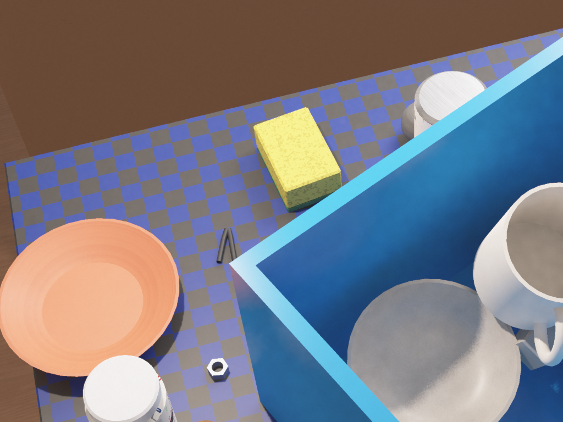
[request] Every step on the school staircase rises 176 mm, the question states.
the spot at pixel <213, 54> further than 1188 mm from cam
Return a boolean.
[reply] True
